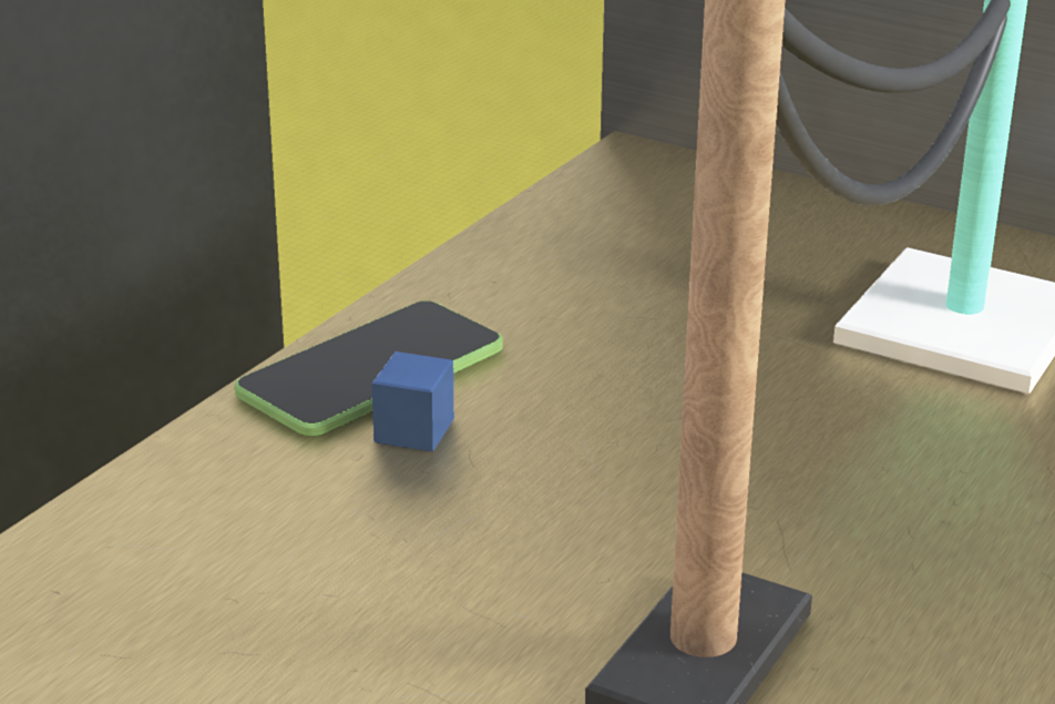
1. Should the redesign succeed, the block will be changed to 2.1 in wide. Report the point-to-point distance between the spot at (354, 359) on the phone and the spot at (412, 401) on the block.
~3.7 in.
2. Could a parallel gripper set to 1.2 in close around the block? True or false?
False.
